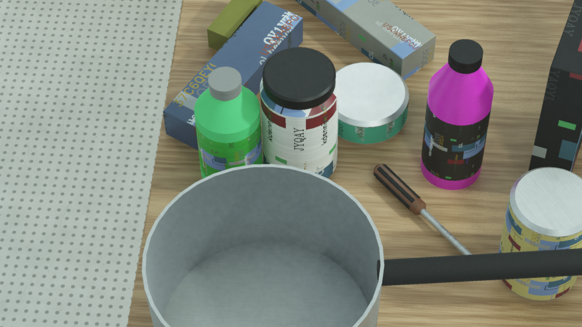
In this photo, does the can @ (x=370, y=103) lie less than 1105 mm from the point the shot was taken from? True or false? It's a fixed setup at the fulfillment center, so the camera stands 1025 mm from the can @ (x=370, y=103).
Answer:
true
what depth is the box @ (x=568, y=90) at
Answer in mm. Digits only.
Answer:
908
